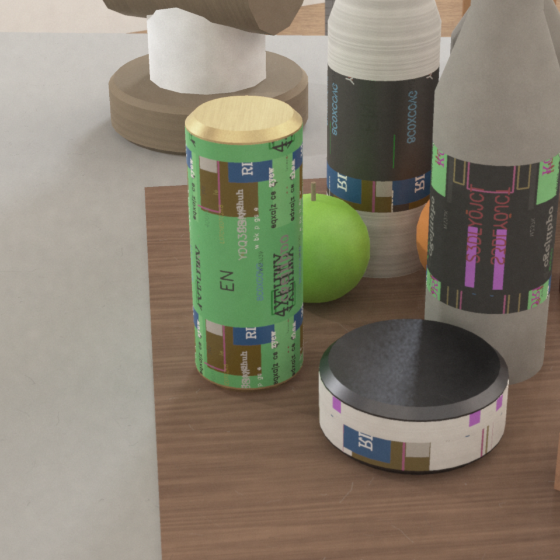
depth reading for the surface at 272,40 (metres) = 1.148
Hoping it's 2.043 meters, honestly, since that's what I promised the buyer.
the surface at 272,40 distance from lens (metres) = 1.148
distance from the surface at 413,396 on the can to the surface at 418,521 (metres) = 0.054
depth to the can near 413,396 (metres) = 0.585
